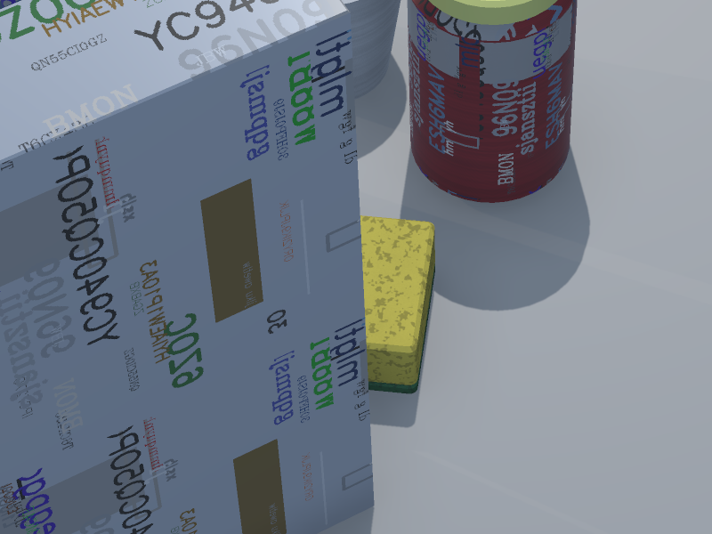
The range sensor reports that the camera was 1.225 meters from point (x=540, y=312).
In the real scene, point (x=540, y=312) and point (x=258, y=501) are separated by 0.181 meters, point to point.
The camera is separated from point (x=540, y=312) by 1.225 meters.
